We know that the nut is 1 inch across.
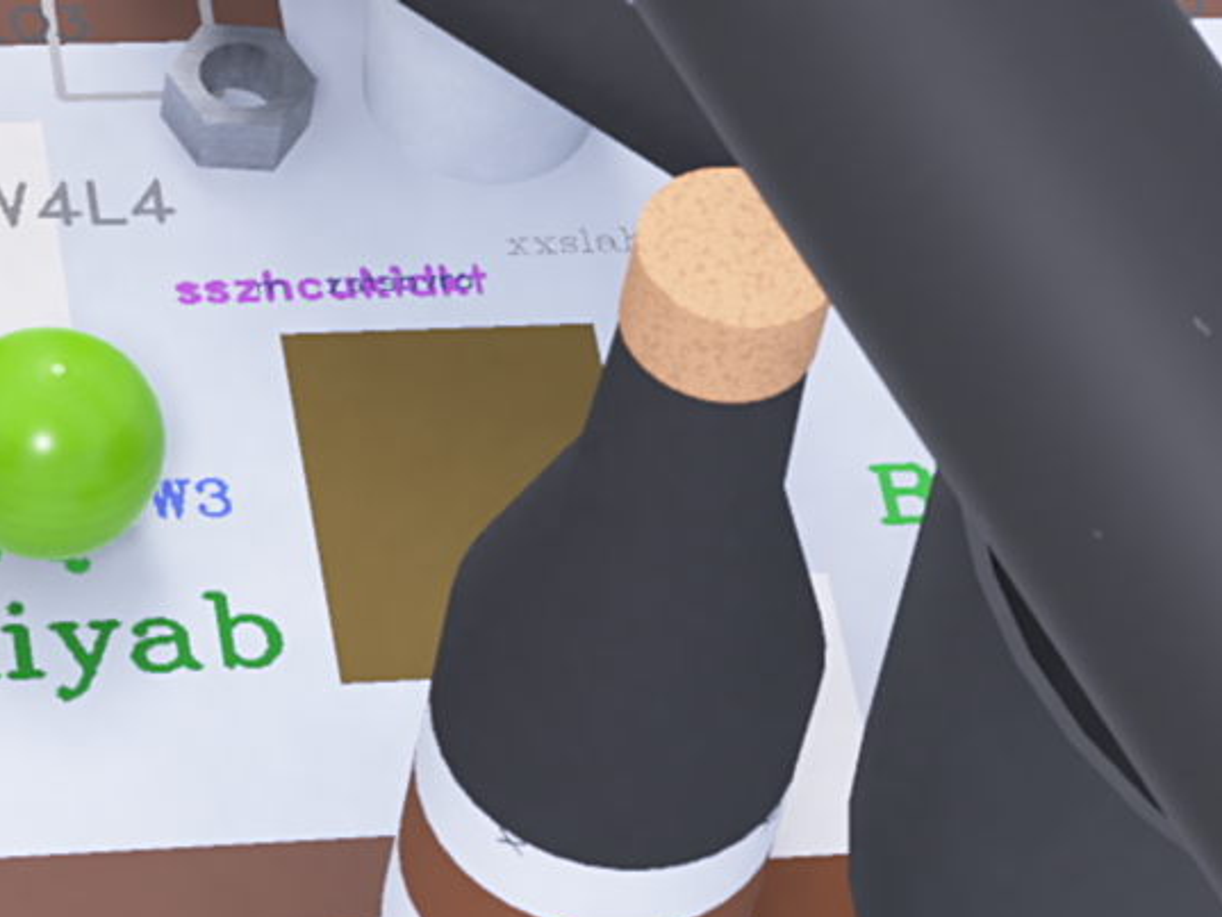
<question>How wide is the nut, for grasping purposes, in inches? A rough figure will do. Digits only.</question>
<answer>1</answer>
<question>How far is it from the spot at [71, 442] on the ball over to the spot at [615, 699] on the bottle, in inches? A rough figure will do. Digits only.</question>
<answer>7</answer>
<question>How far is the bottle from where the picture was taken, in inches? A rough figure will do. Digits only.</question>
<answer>31</answer>
